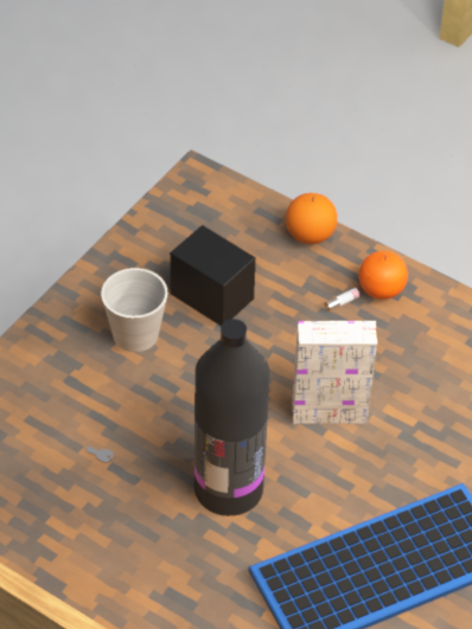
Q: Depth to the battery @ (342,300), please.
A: 2.46 m.
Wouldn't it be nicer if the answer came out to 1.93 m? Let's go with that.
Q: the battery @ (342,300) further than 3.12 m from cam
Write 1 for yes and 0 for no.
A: 0
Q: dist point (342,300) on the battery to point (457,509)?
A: 0.37 m.
